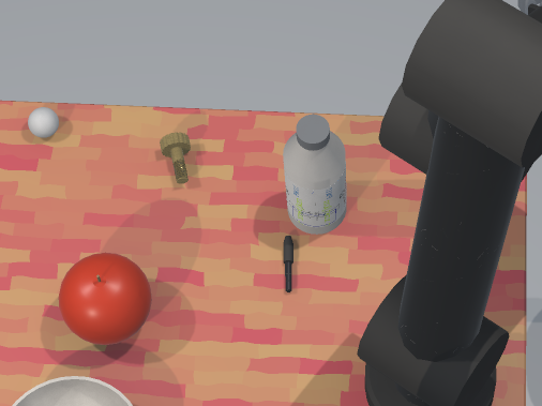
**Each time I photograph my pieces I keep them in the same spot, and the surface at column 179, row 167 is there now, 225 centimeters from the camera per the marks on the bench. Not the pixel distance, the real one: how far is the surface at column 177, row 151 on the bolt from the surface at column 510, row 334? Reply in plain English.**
I get 50 centimeters.

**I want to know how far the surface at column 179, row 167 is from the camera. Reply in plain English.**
The depth is 225 centimeters.

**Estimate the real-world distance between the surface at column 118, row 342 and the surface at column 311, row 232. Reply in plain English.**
Straight line: 29 centimeters.

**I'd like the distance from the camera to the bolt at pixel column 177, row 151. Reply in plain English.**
226 centimeters.

